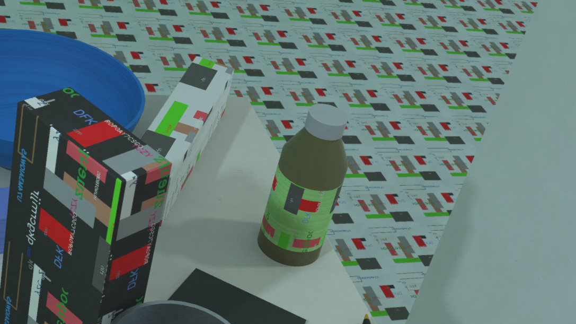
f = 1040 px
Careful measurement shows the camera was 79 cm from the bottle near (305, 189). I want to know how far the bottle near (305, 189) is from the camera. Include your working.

Distance from the camera ≈ 79.0 cm (your figure)
So the depth is 79.0 cm.
